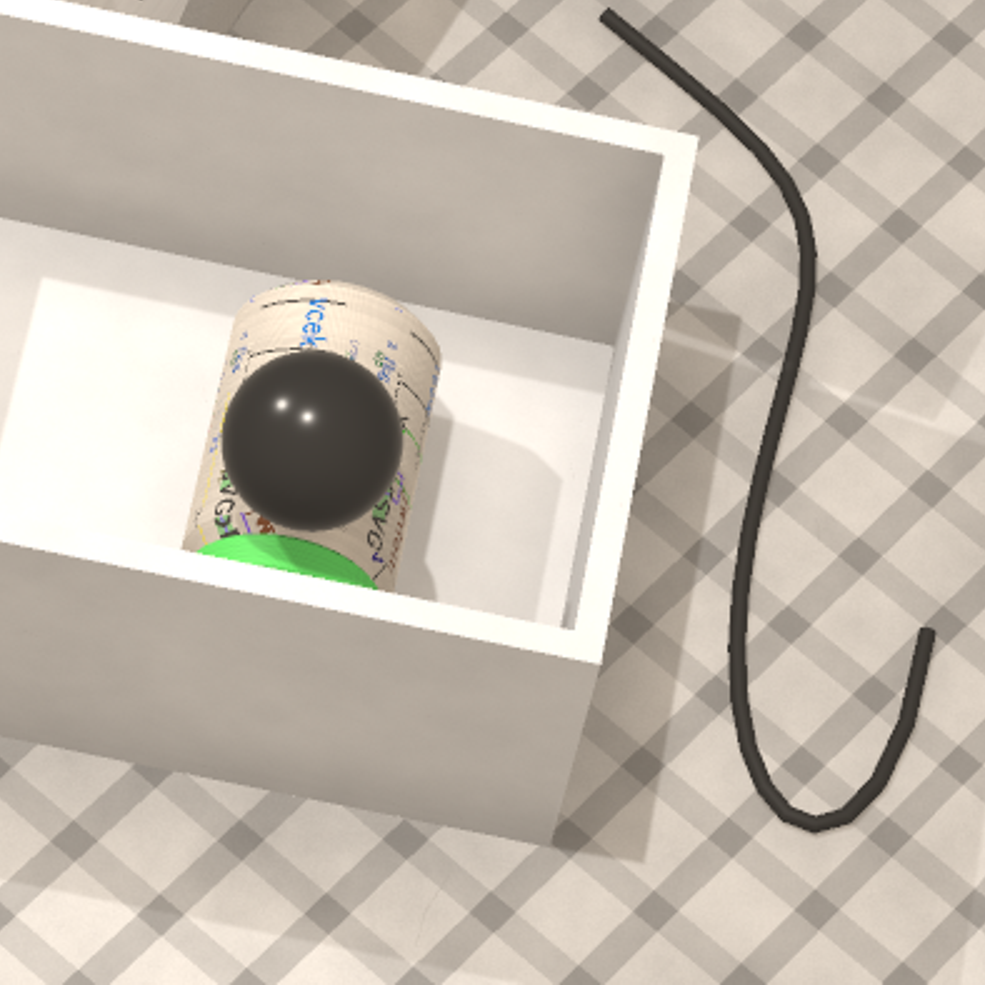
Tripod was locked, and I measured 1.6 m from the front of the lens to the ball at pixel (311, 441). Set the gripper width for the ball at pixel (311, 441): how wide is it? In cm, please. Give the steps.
Depth = 160.0 cm (given)
Endpoints: (221, 441), (401, 441)
Size in the image = 401 - 221 = 180 px
Focal length ≈ 6660 px
True size = depth × size in the image / focal length = 160.0 × 180 / 6660 = 4.3 cm
